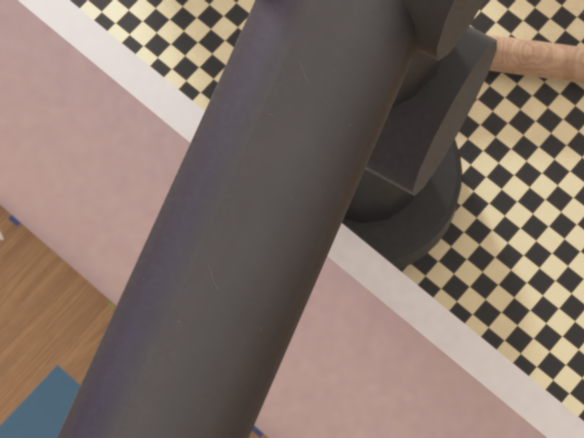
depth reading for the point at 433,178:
107 cm.
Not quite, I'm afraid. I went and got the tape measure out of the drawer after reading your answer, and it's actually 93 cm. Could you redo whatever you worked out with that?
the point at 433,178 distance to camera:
93 cm.
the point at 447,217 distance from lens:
92 cm.
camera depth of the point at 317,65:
60 cm.
